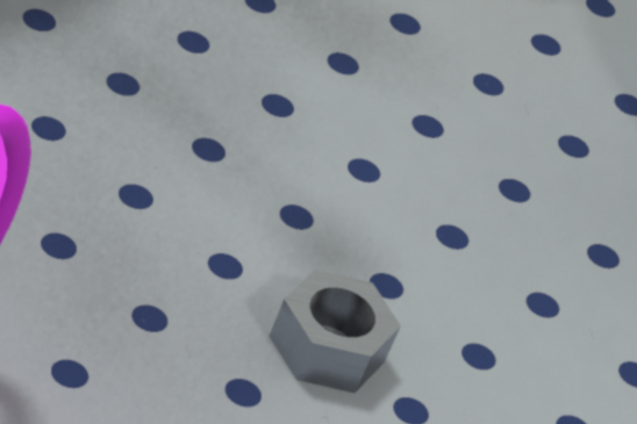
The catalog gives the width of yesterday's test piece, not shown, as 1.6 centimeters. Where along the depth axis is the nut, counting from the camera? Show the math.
Real size ≈ 3.5 cm
Opposite edges: (281, 309), (387, 352)
Size in pixels = √((387 - 281)² + (352 - 309)²) = 114 px
Focal length ≈ 2810 px
Distance = focal length × real size / size in pixels = 2810 × 3.5 / 114 = 86.3 cm
